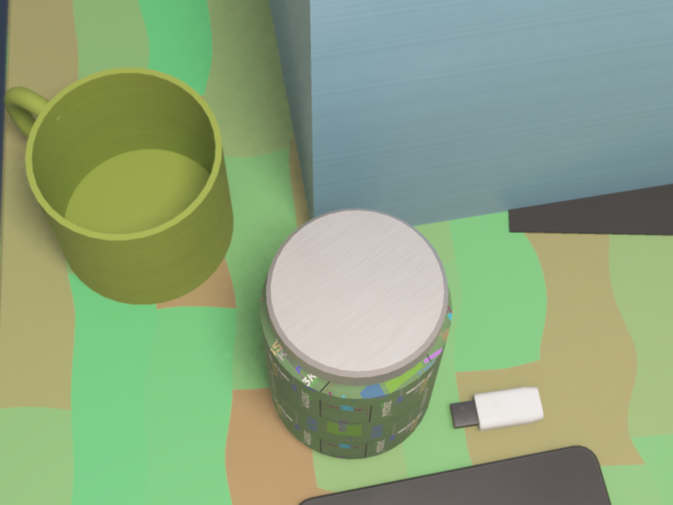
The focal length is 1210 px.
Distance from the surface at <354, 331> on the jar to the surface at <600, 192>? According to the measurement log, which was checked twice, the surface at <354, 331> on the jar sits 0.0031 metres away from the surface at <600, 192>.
Roughly 0.218 metres. The 0.0031 metres figure must have the wrong number or unit.
